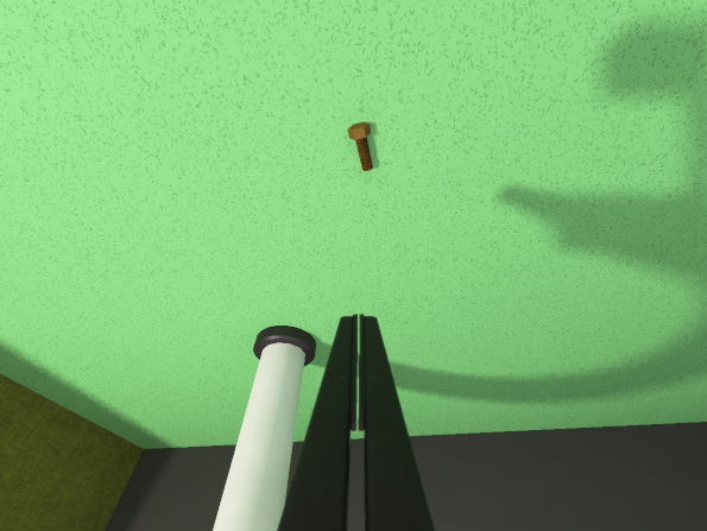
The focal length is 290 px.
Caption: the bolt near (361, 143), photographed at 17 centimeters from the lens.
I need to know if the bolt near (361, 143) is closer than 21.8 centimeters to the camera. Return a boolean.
true

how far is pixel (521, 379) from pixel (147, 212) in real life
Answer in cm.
44

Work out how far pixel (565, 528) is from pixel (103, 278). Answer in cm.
64.2

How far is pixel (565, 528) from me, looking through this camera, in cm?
39.6

